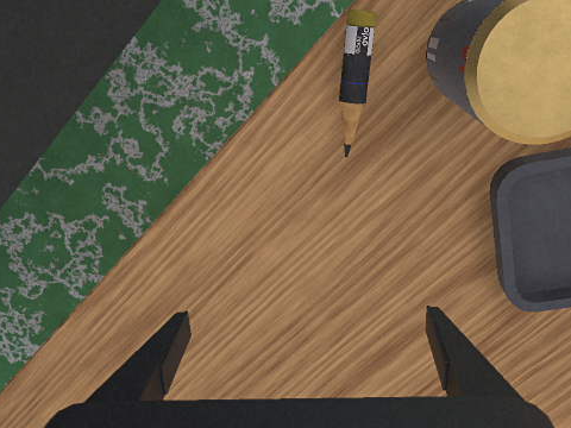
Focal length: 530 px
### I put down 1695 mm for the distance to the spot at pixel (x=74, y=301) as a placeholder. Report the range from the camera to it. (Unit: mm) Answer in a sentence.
It's roughly 1380 mm from the lens.

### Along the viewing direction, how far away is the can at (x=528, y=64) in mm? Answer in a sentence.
I'd estimate 214 mm.

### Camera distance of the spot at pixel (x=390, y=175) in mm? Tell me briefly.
Roughly 361 mm from the viewpoint.

